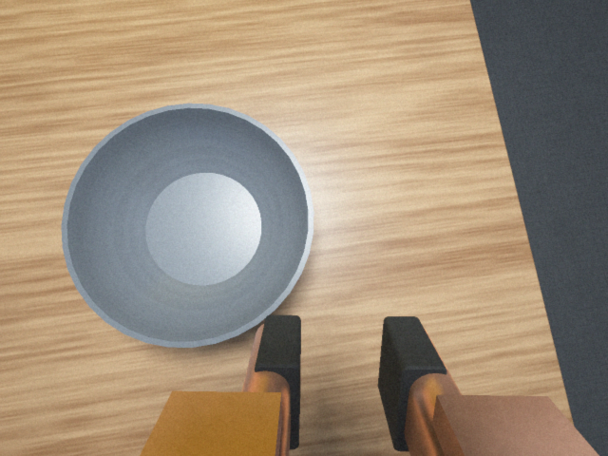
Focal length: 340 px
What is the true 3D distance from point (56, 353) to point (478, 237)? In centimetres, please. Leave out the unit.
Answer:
27.6
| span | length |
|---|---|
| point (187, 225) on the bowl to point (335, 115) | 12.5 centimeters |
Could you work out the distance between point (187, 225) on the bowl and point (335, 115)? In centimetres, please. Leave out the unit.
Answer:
12.5
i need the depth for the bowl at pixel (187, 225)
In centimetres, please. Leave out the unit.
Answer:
21.4
